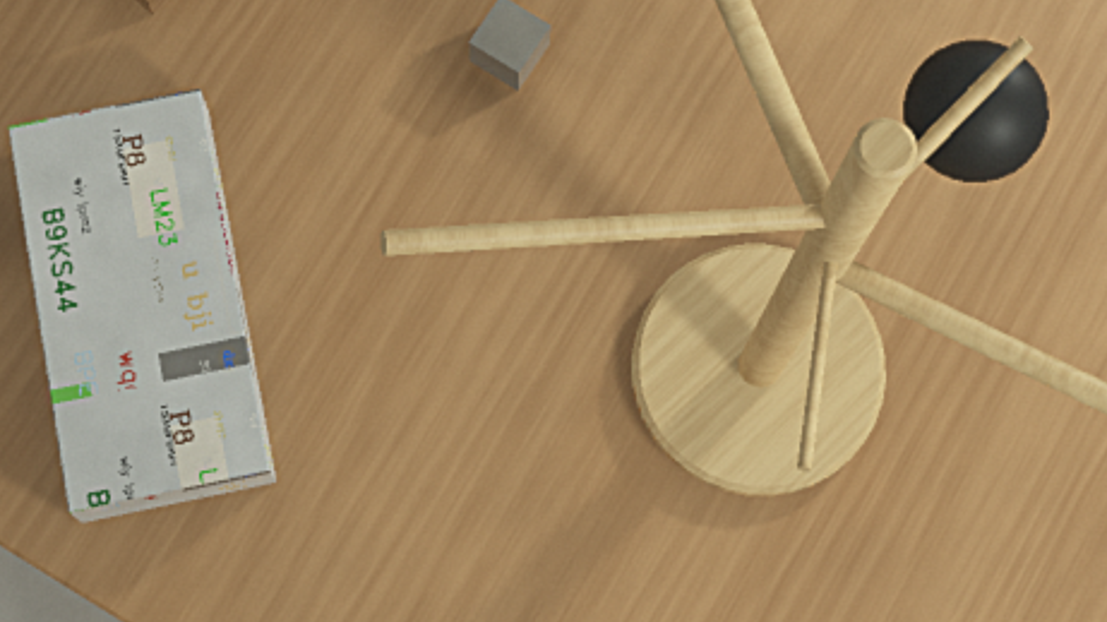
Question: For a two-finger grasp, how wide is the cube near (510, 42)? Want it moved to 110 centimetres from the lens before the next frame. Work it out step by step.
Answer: Distance from the camera: about 116.5 cm
Edges: (483, 25), (537, 61)
Span in the image = sqrt((537 - 483)^2 + (61 - 25)^2) = 65 px
Focal length: about 2390 px
Actual span = distance from the camera * span in the image / focal length = 116.5 * 65 / 2390 = 3.2 cm
